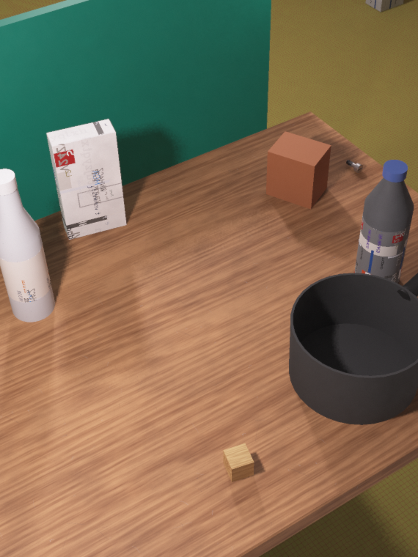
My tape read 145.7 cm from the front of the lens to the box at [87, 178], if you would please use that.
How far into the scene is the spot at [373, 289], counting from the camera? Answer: The camera is 130.9 cm from the spot at [373, 289].
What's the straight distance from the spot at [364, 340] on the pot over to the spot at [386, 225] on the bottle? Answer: I get 18.9 cm.
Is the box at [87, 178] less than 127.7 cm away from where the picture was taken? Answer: no
